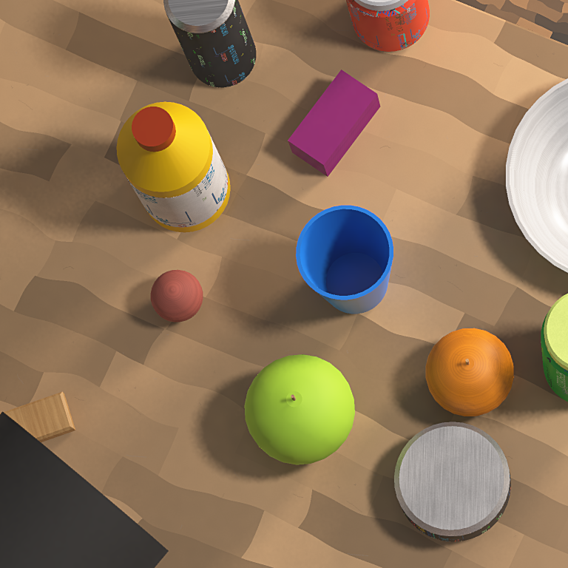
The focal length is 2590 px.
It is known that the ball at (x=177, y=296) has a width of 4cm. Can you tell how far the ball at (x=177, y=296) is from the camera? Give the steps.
Actual size ~ 4.0 cm, as given
Edge pixels: (153, 307), (199, 284)
Size in pixels = sqrt((199 - 153)**2 + (307 - 284)**2) = 51 px
Depth = focal length * actual size / size in pixels = 2590 * 4.0 / 51 = 203.1 cm
